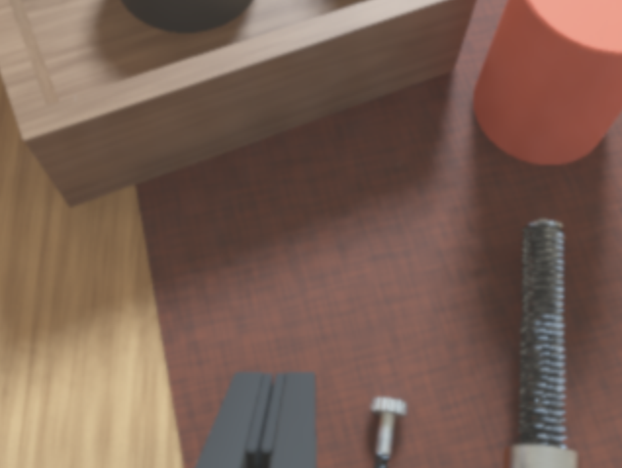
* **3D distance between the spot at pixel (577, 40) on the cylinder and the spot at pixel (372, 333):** 93 mm
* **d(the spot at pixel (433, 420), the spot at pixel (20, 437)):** 108 mm
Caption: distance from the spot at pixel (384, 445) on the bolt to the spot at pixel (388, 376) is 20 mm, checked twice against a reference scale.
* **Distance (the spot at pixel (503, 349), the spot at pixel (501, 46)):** 83 mm
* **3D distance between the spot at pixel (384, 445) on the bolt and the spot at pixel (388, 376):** 20 mm
